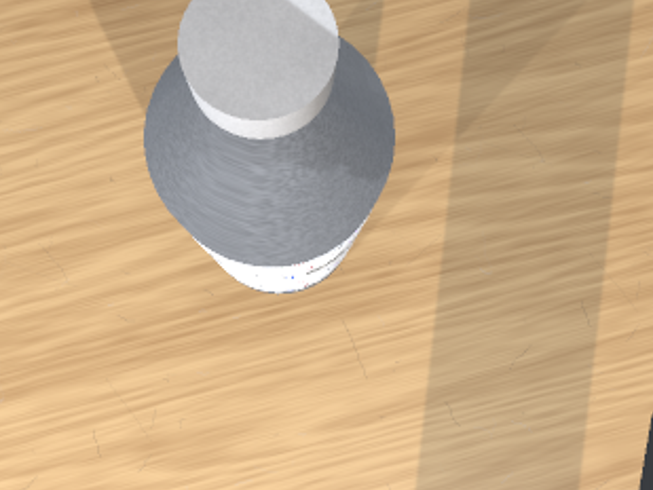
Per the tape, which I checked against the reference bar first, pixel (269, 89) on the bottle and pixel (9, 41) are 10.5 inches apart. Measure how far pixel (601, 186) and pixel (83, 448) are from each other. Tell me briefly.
Straight line: 10.4 inches.

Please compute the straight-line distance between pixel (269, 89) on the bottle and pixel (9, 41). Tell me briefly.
Using the given value, 10.5 inches.

